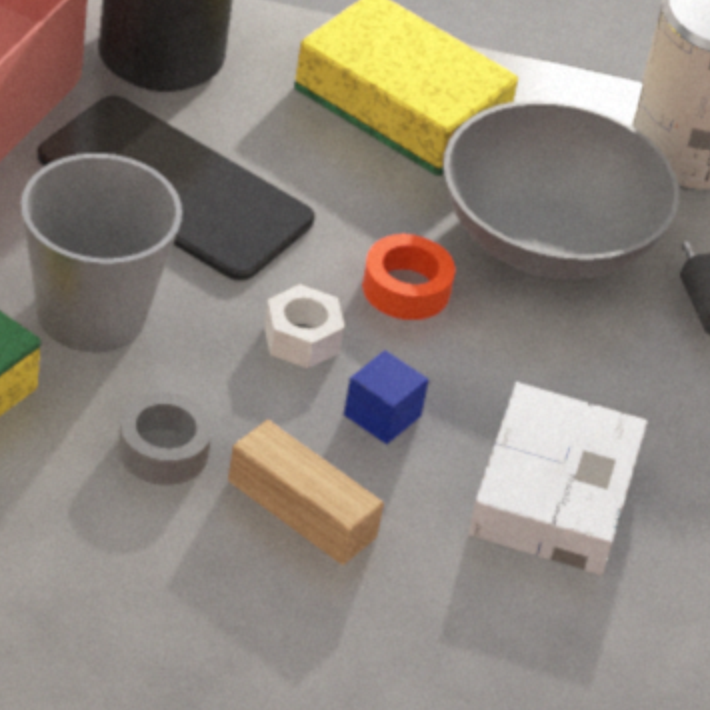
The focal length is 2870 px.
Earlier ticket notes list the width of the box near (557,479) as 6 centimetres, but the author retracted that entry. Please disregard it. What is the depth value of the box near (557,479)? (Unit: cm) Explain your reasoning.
Real size ≈ 7.0 cm
Opposite edges: (490, 458), (623, 497)
Size in the image = √((623 - 490)² + (497 - 458)²) = 139 px
Distance = focal length · real size / size in the image = 2870 · 7.0 / 139 = 144.5 cm
